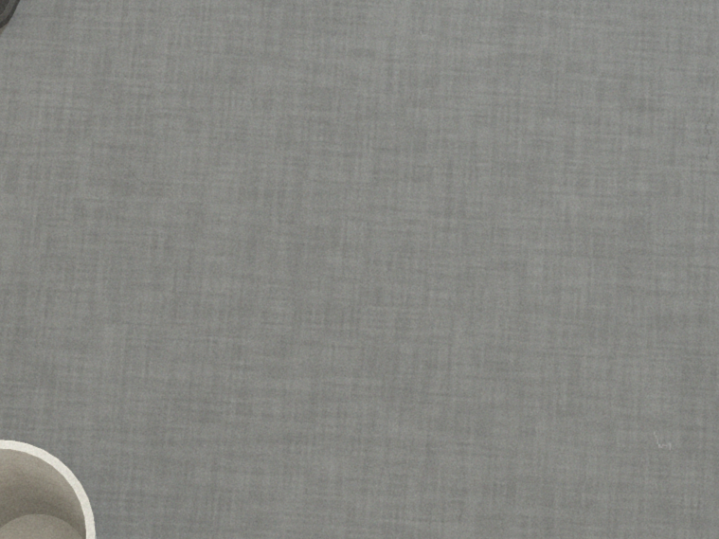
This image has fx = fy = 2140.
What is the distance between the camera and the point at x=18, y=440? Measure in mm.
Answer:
831
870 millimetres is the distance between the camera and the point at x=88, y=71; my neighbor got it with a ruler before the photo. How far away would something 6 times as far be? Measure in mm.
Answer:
5220
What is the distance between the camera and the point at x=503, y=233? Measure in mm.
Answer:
850
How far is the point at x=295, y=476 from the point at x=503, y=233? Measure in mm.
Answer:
127
